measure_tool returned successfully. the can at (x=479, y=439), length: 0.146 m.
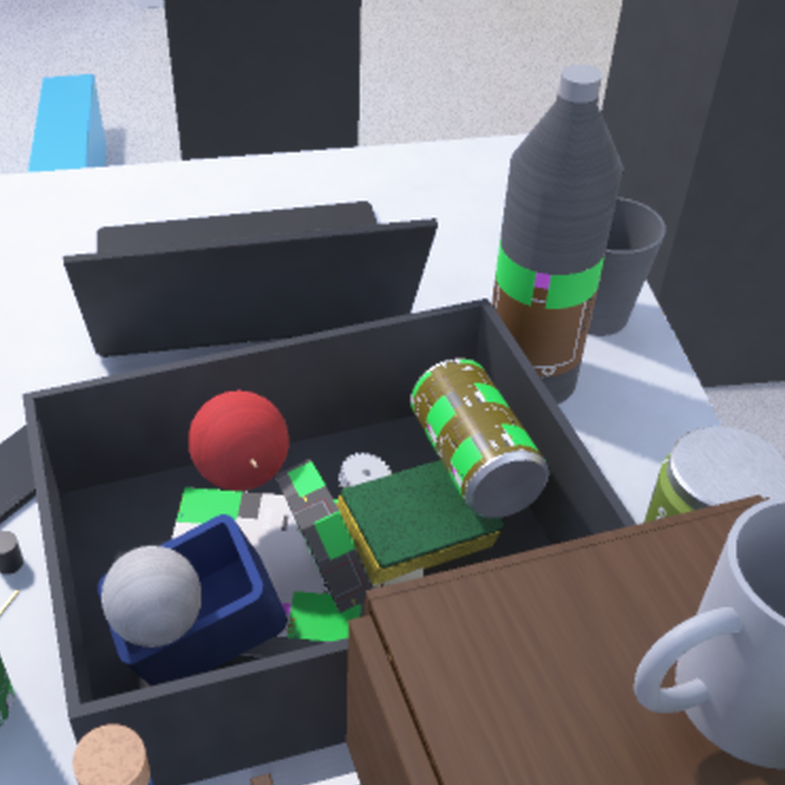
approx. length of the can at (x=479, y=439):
0.146 m
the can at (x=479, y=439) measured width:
0.07 m
